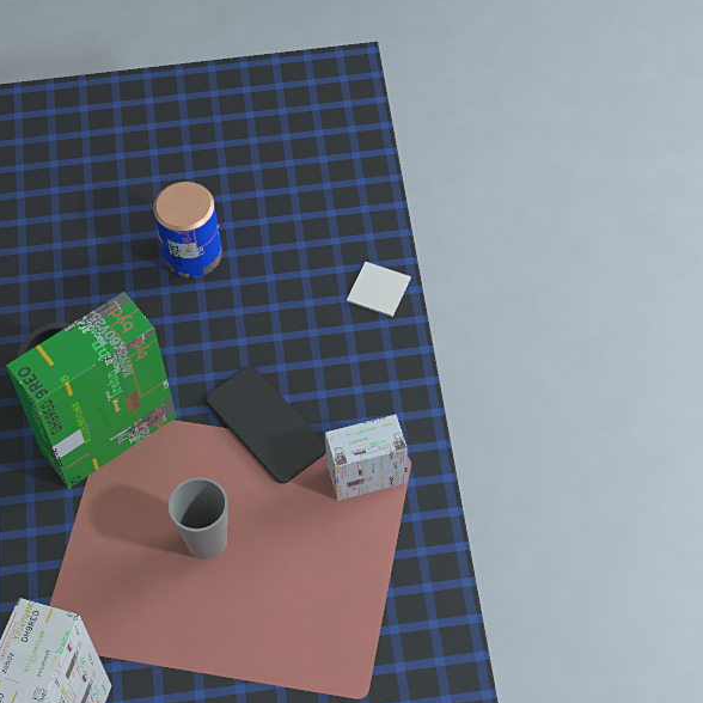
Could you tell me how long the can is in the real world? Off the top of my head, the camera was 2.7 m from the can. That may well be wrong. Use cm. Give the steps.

Depth: about 201.1 cm
Edges: (179, 183), (197, 276)
Apparent size = sqrt((197 - 179)^2 + (276 - 183)^2) = 95 px
Focal length: about 1630 px
True size = depth * apparent size / focal length = 201.1 * 95 / 1630 = 11.7 cm
